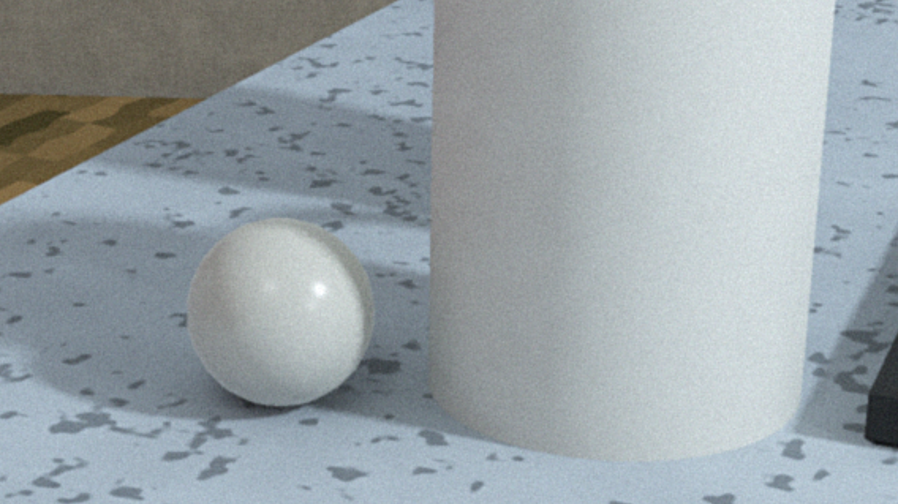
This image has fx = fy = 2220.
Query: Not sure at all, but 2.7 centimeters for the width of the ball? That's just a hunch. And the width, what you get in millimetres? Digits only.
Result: 39
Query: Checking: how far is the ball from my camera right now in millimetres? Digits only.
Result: 451
